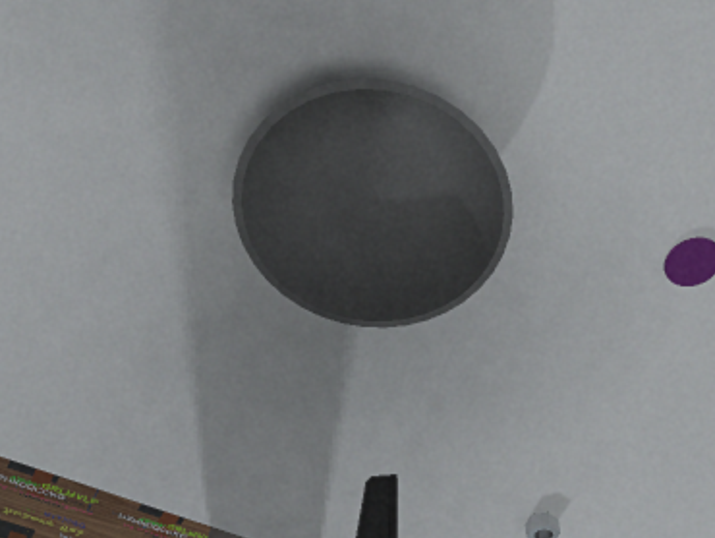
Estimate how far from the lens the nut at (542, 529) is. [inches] 13.5in
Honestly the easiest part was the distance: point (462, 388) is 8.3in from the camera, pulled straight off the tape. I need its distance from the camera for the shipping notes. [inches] 8.3in
